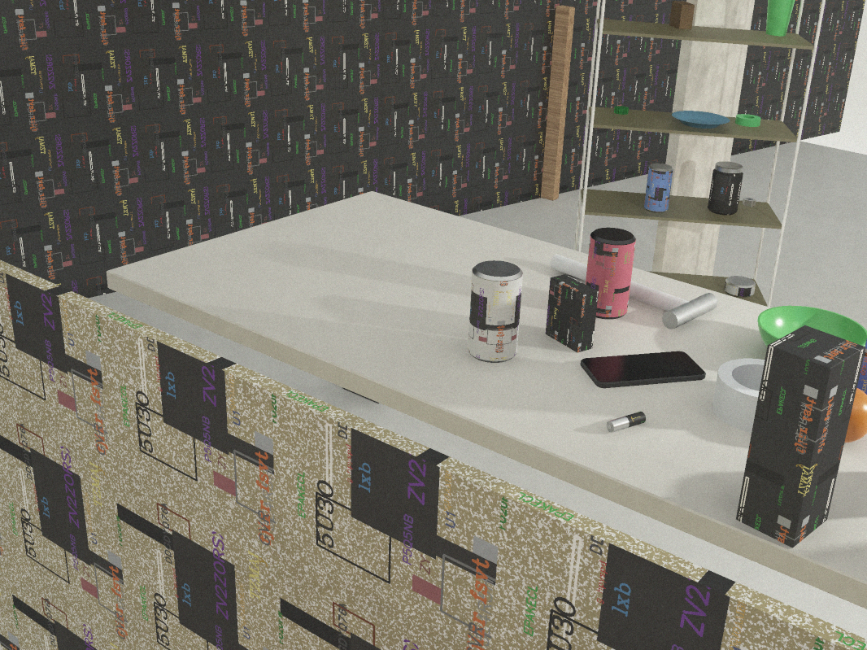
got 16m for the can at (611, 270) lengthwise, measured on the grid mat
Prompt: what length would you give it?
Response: That 16m doesn't fit this picture. I'd estimate 0.13m.

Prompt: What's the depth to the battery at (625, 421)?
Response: Around 1.24m.

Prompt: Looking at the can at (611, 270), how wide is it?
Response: Somewhere near 0.06m.

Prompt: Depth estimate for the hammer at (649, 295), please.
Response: Somewhere near 1.59m.

